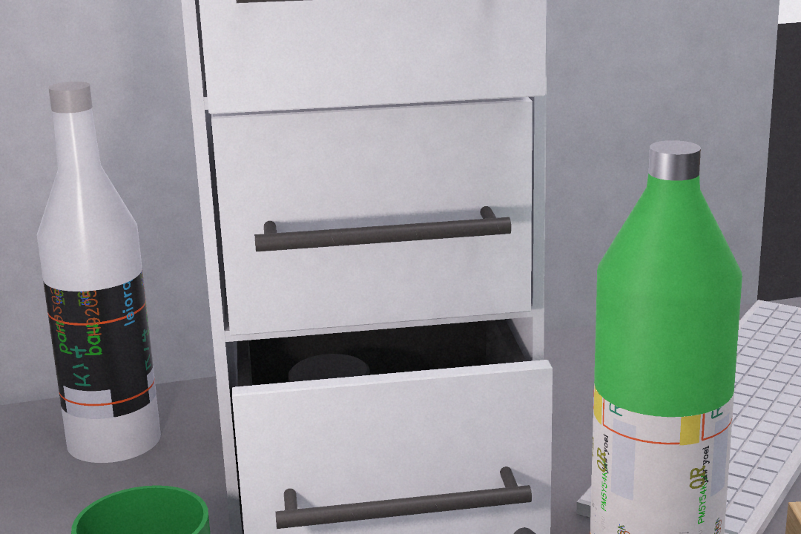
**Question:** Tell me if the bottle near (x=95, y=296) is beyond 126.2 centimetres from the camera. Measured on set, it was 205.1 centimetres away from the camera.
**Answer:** yes

